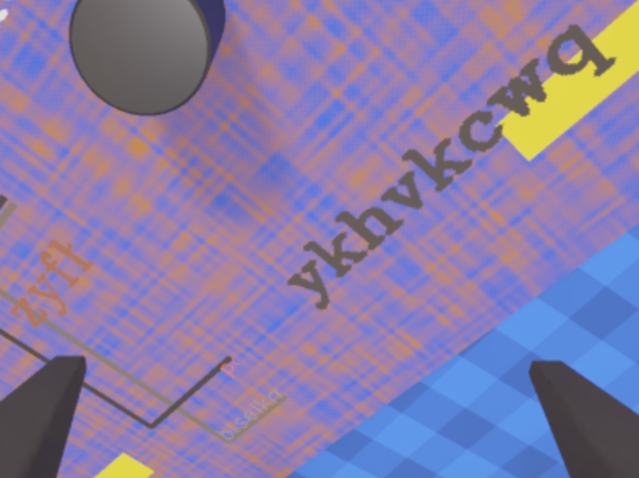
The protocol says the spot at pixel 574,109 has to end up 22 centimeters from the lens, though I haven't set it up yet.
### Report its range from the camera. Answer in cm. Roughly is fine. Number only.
20

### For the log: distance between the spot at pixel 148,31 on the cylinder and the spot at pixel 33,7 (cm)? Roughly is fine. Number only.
6

